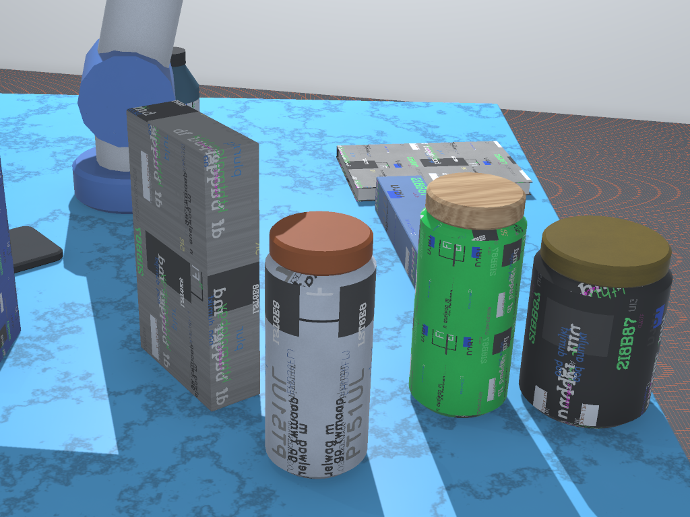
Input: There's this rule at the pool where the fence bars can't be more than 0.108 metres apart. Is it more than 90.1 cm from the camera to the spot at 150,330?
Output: no
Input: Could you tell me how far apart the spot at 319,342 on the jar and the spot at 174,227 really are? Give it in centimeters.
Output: 14.3
